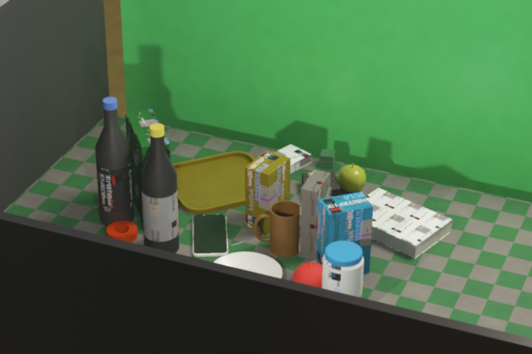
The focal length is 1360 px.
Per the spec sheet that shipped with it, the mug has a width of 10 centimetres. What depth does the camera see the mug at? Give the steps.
True size = 10.0 cm, as given
Endpoints: (253, 228), (298, 229)
Size in the image = sqrt((298 - 253)**2 + (229 - 228)**2) = 45 px
Distance from the camera = focal length * true size / size in the image = 1360 * 10.0 / 45 = 302.2 cm
